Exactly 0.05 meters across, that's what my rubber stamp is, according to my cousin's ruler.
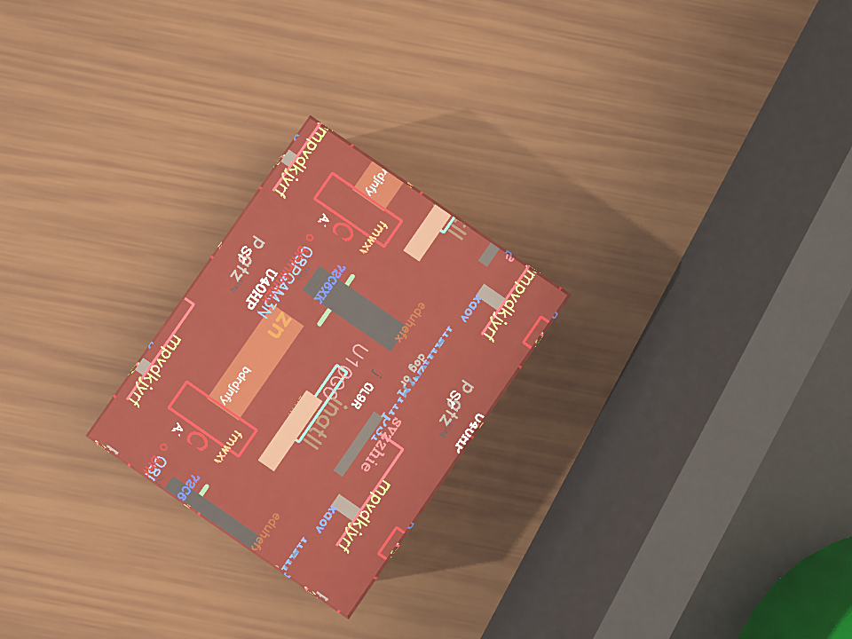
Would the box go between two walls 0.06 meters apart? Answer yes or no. no
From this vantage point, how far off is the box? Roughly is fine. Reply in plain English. 0.19 meters, roughly.
